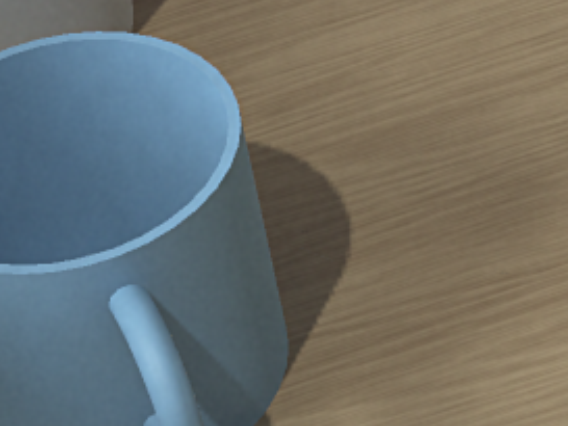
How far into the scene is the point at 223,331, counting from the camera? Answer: about 69.2 centimetres
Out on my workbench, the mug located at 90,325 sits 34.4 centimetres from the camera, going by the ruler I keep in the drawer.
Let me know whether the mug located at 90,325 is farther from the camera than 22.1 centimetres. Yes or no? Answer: yes
